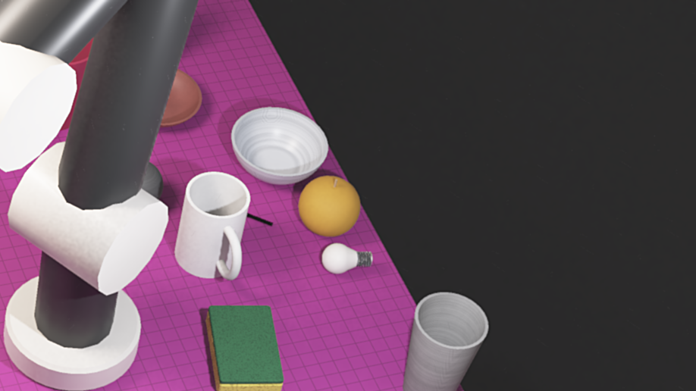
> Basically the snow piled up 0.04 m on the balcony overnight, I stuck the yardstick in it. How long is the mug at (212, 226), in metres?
I make the mug at (212, 226) about 0.11 m.
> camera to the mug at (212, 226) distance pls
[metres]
Around 2.17 m.
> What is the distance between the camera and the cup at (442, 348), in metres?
Maybe 2.06 m.
